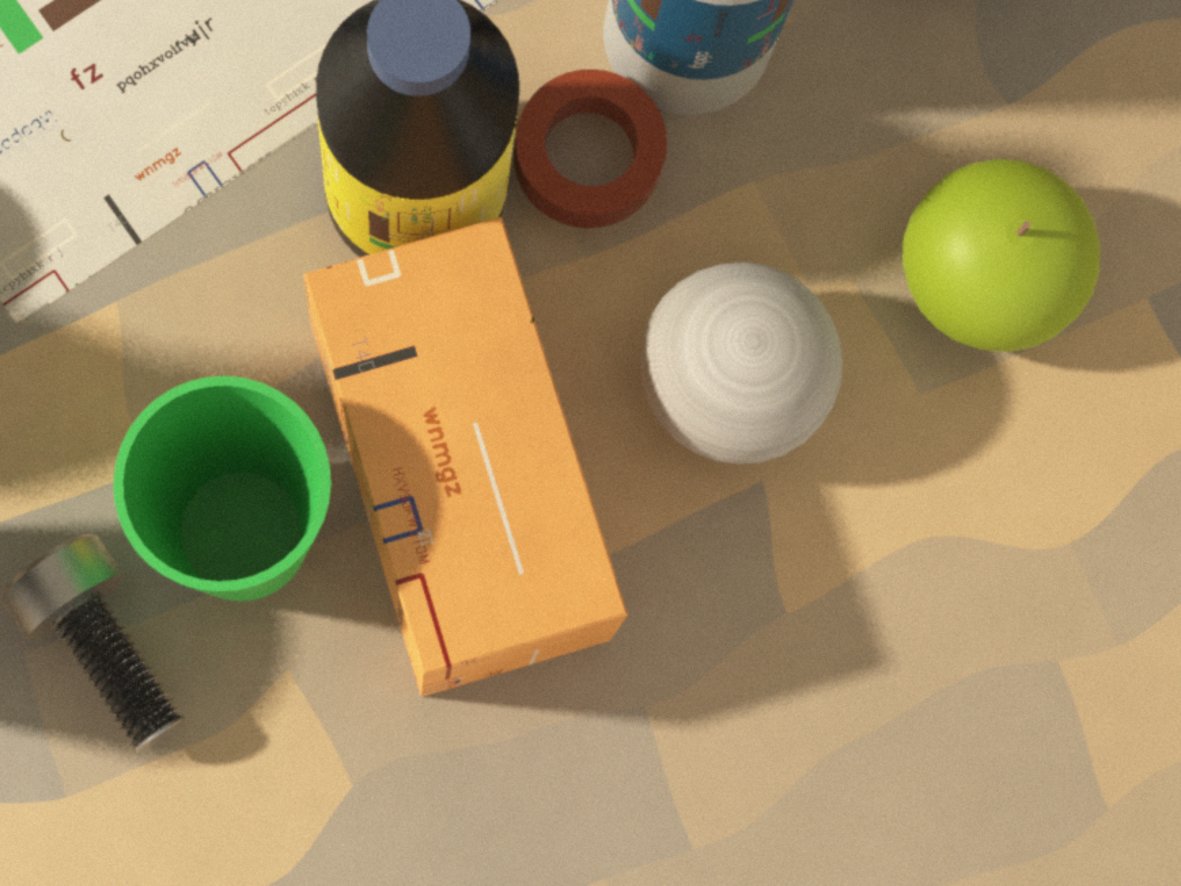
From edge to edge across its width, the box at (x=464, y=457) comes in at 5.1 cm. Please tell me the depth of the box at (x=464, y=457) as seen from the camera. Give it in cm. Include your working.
Actual size: about 5.1 cm (as stated)
Opposite edges: (358, 486), (567, 424)
Size in pixels = sqrt((567 - 358)^2 + (486 - 424)^2) = 218 px
Focal length: about 2740 px
Distance from the camera = focal length * actual size / size in pixels = 2740 * 5.1 / 218 = 64.1 cm
